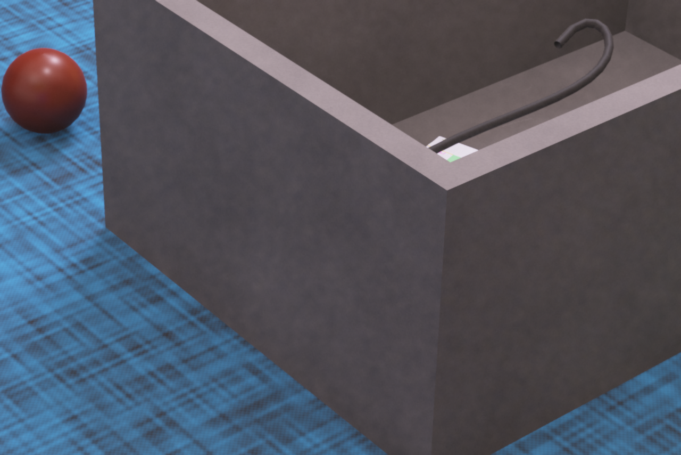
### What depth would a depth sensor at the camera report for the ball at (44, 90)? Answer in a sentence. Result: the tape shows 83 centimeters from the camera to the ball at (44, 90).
No need to estimate: it's 83 centimeters.

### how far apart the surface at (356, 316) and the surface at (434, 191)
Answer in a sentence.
I get 8 centimeters.

